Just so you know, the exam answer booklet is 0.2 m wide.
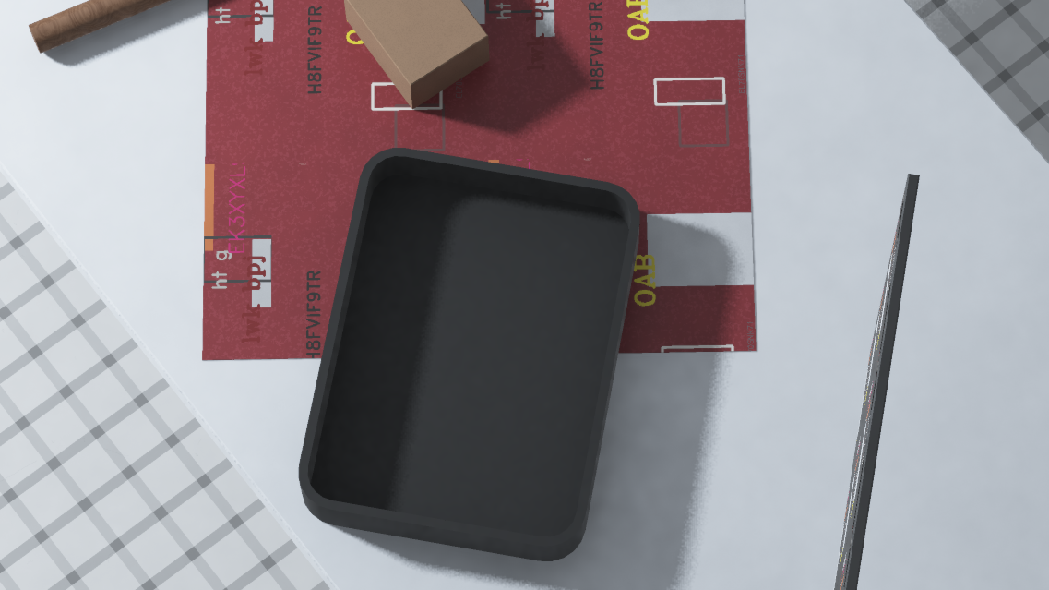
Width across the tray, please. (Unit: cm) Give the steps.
Distance ≈ 321.6 cm
Opposite edges: (328, 327), (612, 380)
Apparent span = √((612 - 328)² + (380 - 327)²) = 289 px
Focal length ≈ 4150 px
Actual span = distance · apparent span / focal length = 321.6 · 289 / 4150 = 22.4 cm
